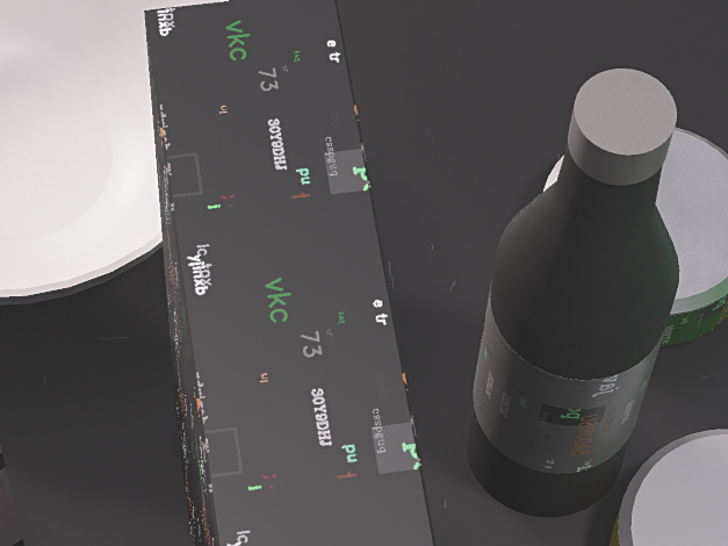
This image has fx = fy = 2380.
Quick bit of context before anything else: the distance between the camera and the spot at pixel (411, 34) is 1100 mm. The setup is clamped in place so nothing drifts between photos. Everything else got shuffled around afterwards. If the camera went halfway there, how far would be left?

That would be 550 mm.

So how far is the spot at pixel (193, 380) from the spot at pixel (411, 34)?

Straight line: 444 mm.

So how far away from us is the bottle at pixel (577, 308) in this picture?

The camera is 840 mm from the bottle at pixel (577, 308).

